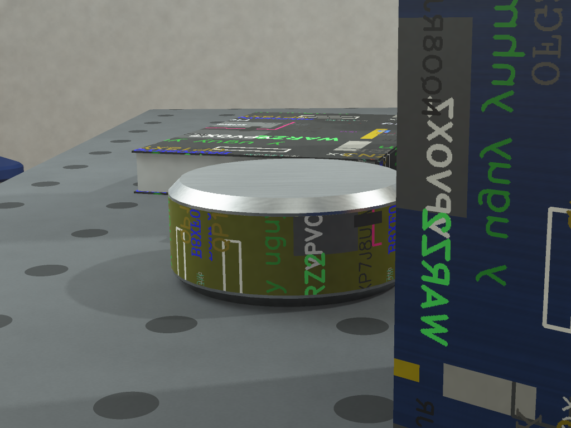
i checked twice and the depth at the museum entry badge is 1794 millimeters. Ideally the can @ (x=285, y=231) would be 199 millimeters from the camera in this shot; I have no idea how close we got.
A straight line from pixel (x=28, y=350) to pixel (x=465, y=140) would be 143 millimeters long.
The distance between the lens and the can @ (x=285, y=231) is 274 millimeters.
